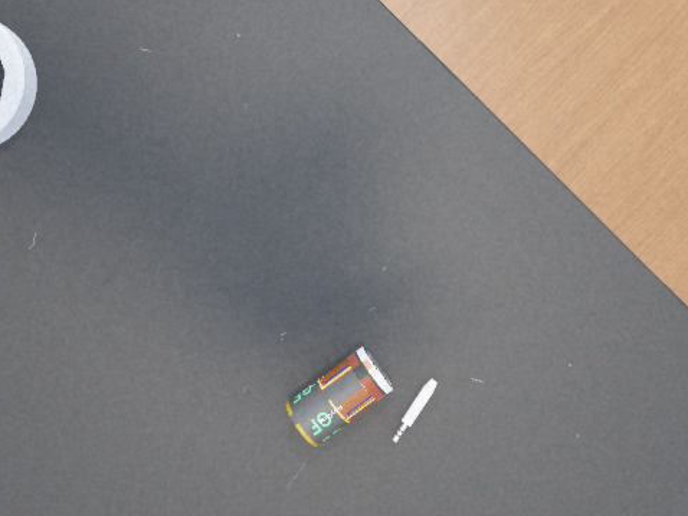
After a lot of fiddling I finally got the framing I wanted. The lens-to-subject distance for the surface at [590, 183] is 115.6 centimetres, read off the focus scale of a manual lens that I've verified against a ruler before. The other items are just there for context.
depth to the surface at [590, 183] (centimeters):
115.6
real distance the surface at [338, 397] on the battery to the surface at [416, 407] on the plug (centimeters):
6
